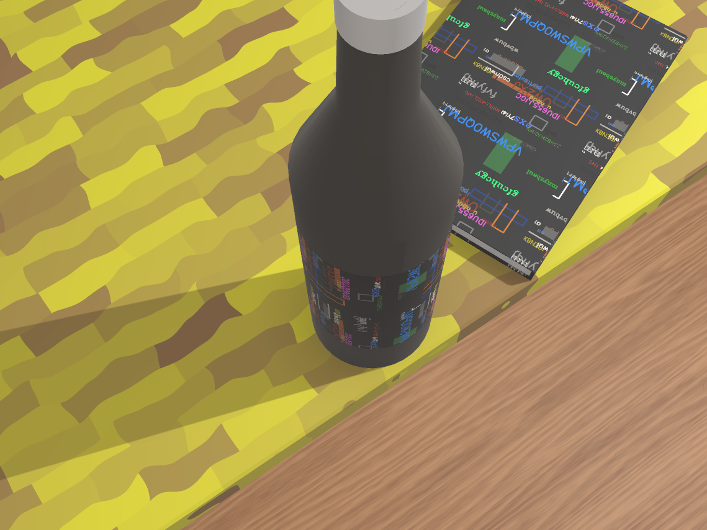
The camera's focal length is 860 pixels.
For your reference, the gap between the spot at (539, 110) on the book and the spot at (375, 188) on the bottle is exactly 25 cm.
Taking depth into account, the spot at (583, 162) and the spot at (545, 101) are 5 cm apart.
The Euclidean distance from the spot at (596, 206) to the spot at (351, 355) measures 17 cm.
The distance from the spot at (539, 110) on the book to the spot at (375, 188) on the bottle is 25 cm.
